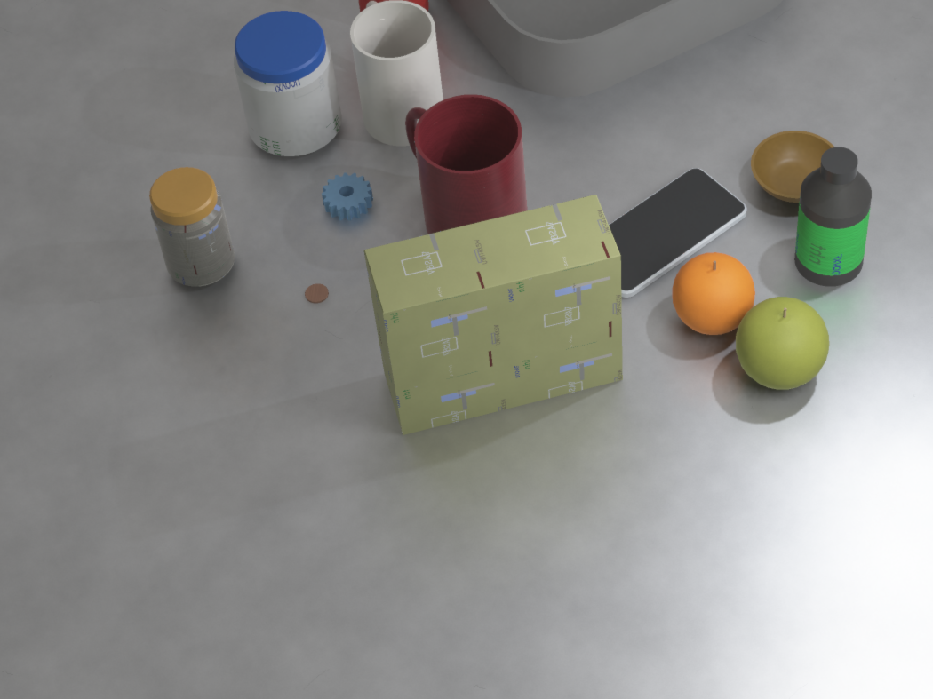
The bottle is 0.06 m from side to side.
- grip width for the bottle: 0.06 m
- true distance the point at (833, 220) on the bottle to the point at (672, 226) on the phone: 0.17 m
